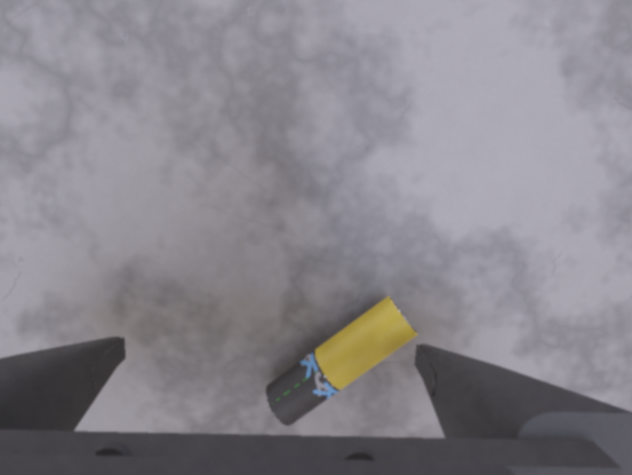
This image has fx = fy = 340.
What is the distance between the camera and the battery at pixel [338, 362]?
Approximately 102 millimeters.
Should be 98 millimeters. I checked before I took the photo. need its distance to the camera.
98 millimeters.
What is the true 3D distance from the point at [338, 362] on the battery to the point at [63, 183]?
Approximately 97 millimeters.
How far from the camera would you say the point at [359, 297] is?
Approximately 108 millimeters.
